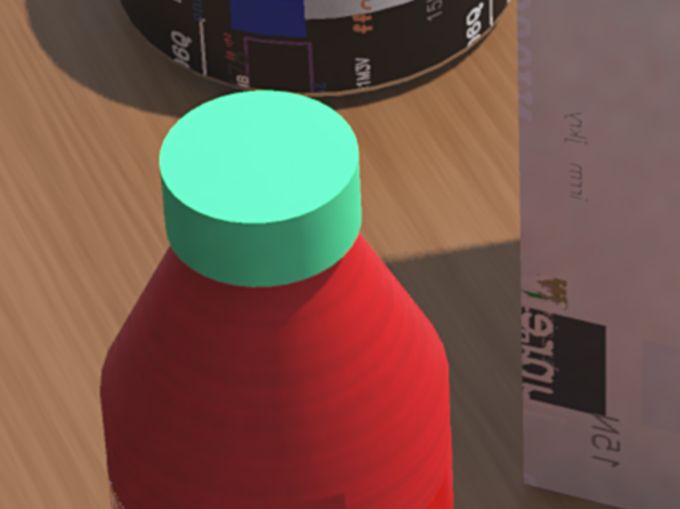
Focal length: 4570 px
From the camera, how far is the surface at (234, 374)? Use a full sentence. The z-distance from the camera to the surface at (234, 374) is 69.4 centimetres.
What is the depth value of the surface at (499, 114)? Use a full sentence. The surface at (499, 114) has a depth from the camera of 92.8 centimetres.
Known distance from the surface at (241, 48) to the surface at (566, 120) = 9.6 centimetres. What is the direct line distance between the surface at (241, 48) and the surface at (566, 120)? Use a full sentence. As the crow flies, the surface at (241, 48) to the surface at (566, 120) is 9.6 centimetres.
